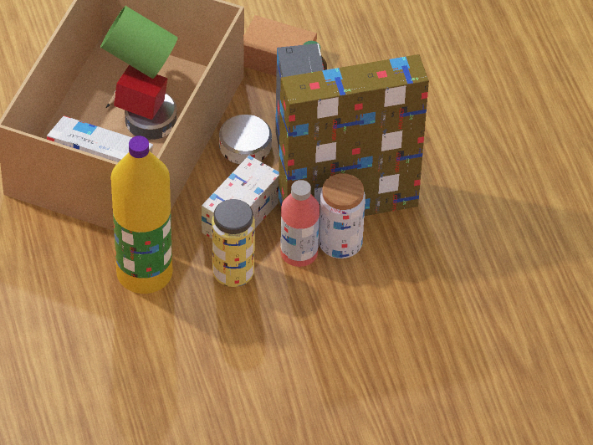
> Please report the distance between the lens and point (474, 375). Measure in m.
4.03 m
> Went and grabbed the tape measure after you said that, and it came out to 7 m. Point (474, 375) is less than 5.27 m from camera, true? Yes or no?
no
